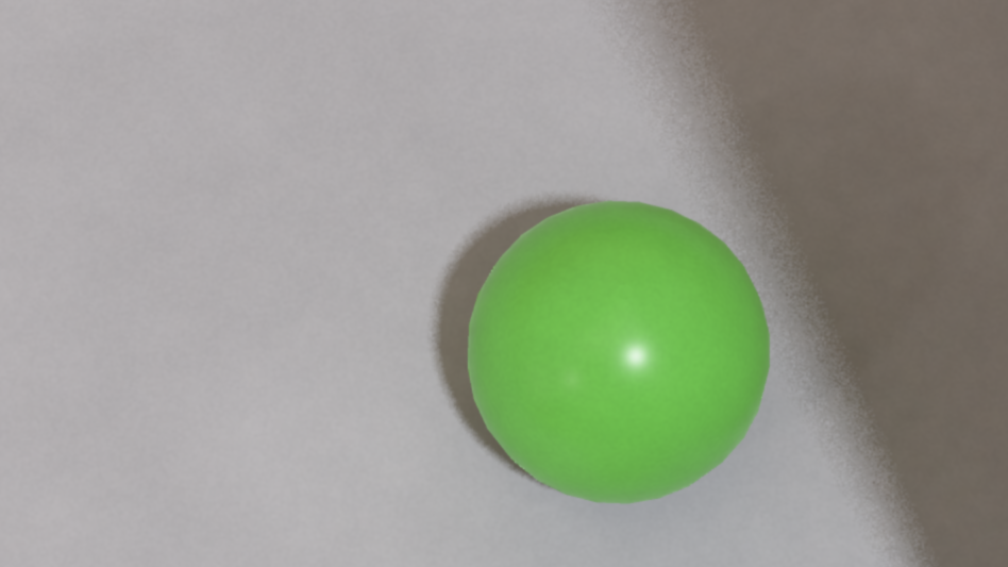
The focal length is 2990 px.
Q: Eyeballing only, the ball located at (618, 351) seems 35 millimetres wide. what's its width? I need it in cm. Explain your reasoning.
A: Depth ~ 38.6 cm
Opposite edges: (468, 352), (769, 352)
Size in pixels = 769 - 468 = 301 px
Real size = depth * size in pixels / focal length = 38.6 * 301 / 2990 = 3.9 cm
